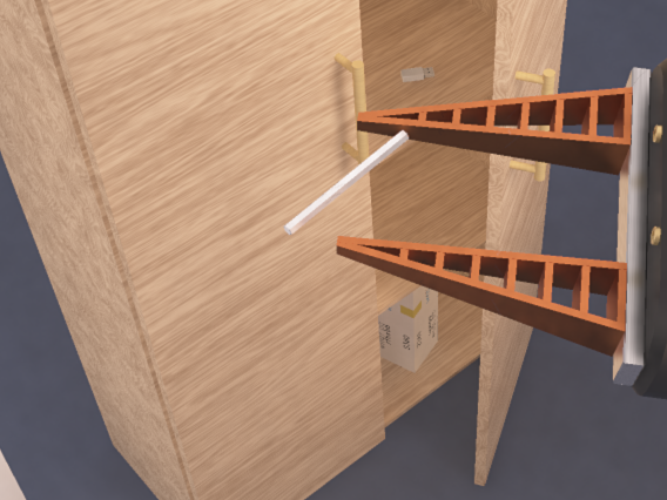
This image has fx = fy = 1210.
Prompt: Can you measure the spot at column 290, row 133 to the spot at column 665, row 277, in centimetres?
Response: Around 84.5 cm, point to point.

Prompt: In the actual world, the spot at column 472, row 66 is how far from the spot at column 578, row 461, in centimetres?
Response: Roughly 57.7 cm in a straight line.

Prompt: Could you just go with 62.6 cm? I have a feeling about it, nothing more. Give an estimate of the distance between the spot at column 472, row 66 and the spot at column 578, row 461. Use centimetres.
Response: Approximately 57.7 cm.

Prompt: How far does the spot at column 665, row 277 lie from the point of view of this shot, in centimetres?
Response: Its depth is about 31.2 cm.

